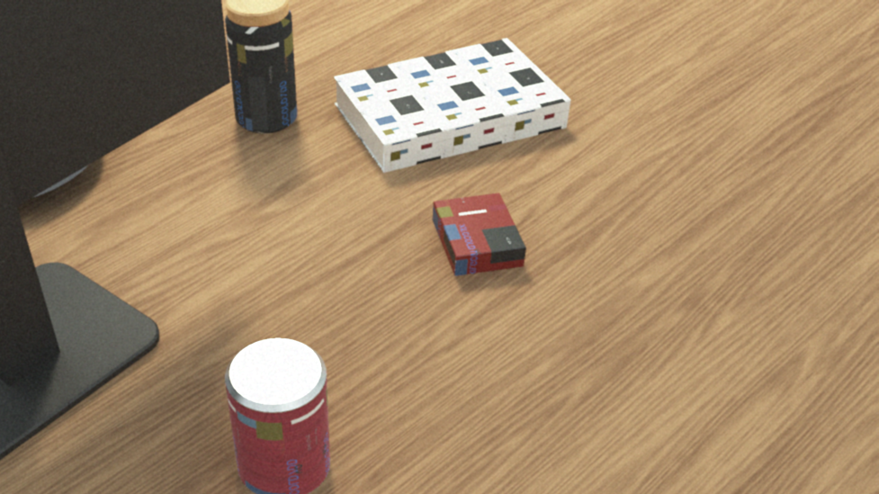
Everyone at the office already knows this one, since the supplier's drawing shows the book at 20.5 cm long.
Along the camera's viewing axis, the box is 88.4 cm out.
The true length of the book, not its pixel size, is 20.5 cm.
